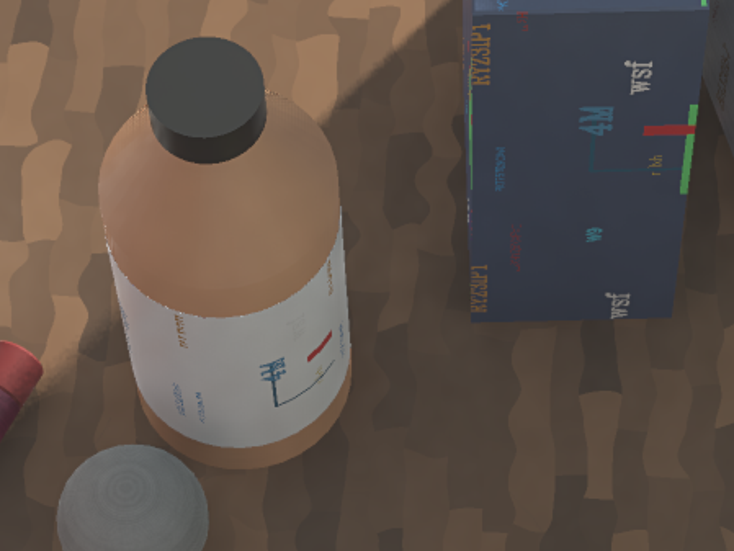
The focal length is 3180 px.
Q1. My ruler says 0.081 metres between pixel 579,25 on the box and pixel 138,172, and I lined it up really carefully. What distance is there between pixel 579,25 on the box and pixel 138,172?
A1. 0.081 metres.

